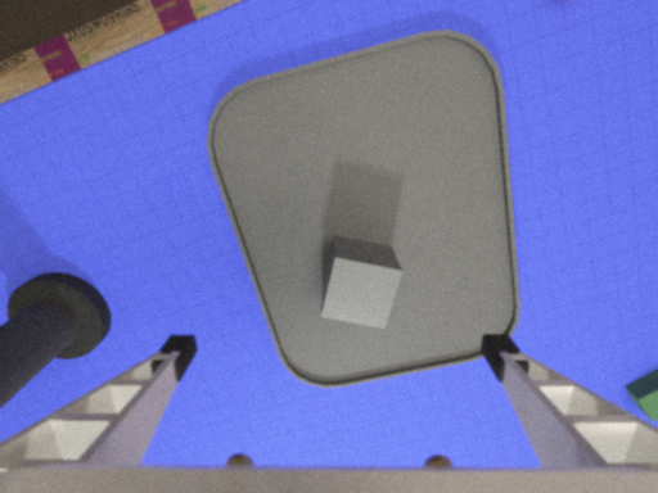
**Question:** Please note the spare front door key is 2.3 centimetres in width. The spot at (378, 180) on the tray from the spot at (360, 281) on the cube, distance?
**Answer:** 9.3 centimetres.

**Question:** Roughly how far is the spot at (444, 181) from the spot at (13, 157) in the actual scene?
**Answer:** 37.7 centimetres.

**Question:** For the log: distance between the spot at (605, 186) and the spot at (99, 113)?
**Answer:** 44.5 centimetres.

